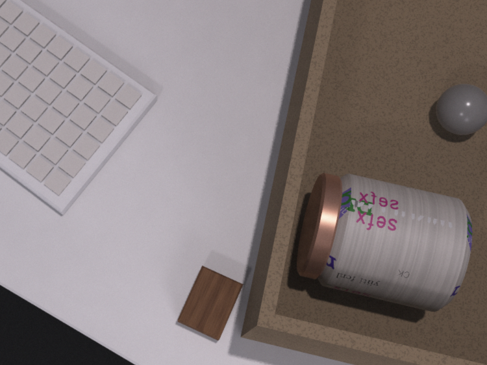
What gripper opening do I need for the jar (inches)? 3.3
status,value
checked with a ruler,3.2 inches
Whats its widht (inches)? 3.2
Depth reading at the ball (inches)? 22
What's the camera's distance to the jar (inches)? 19
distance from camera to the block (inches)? 21.2
